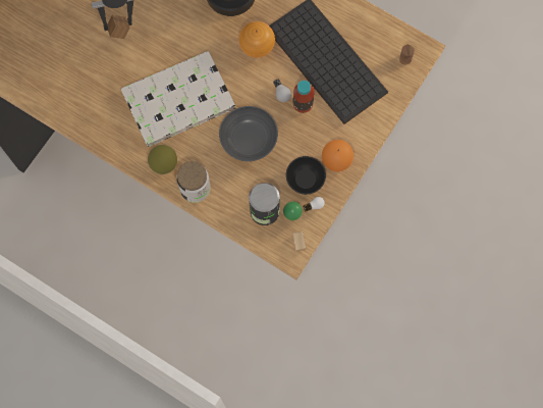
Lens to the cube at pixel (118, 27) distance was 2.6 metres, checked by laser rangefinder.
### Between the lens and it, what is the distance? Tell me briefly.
The camera is 2.6 metres from the cube at pixel (118, 27).

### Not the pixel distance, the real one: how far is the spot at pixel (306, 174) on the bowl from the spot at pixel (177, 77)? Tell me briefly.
It comes to 0.42 metres.

